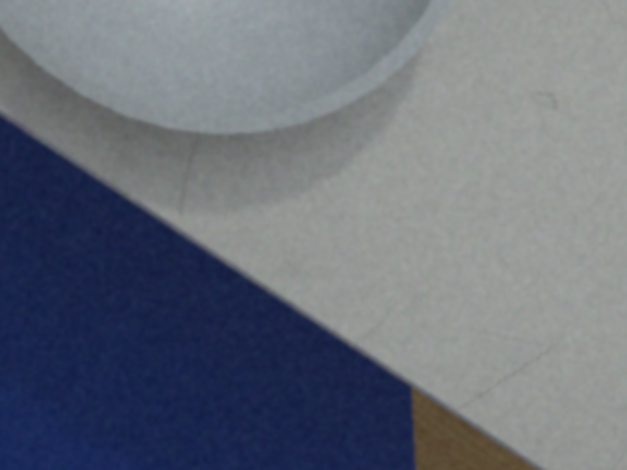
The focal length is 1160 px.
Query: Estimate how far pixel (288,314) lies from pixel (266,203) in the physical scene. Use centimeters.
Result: Approx. 65.1 cm.
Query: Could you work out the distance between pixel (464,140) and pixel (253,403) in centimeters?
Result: Approx. 55.5 cm.
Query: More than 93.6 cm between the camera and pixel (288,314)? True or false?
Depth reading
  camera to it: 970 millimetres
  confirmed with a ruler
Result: True.
